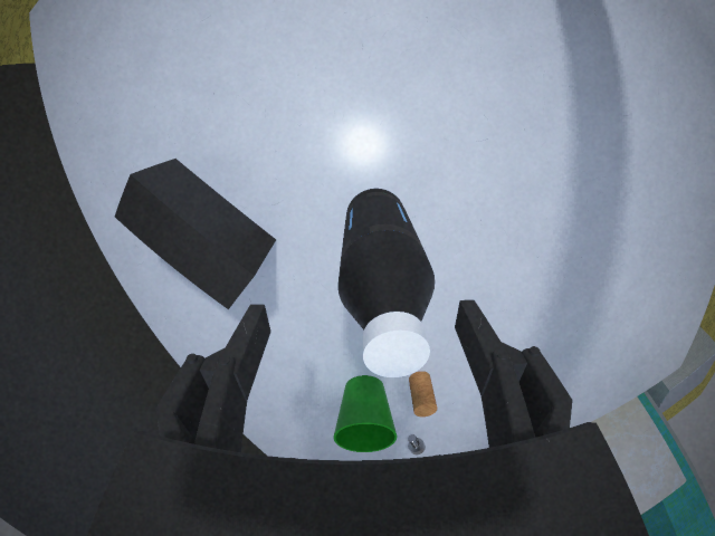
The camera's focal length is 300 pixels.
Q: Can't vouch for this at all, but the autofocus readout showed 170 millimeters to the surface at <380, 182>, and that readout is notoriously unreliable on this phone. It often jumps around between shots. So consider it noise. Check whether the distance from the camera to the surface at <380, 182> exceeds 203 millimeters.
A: Yes
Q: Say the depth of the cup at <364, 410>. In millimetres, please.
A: 340 millimeters
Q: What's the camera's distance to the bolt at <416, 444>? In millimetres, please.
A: 467 millimeters
